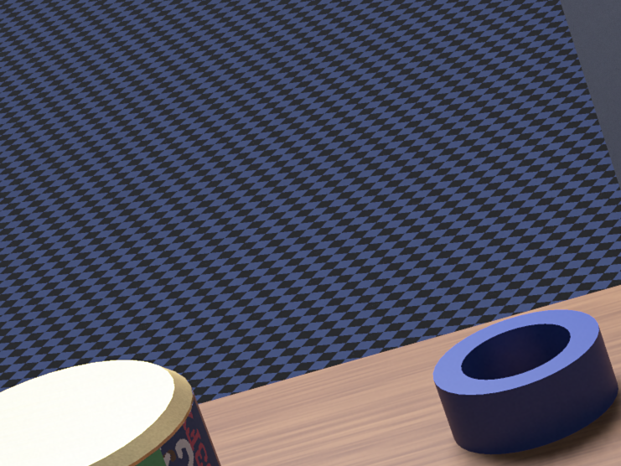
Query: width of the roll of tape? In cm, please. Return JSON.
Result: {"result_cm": 4.8}
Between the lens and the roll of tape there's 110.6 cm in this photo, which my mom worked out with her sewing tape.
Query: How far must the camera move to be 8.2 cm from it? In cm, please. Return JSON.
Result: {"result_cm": 102.4}
